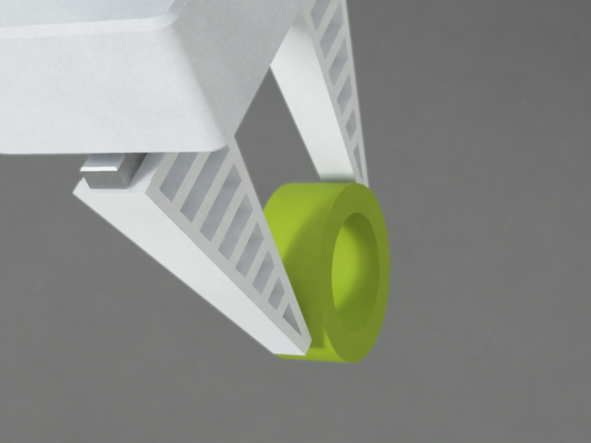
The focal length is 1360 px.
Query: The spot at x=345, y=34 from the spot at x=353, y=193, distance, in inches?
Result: 1.7
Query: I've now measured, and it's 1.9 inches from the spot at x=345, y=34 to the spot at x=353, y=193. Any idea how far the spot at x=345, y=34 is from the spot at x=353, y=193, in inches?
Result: 1.9
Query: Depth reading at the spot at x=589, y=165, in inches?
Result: 29.7
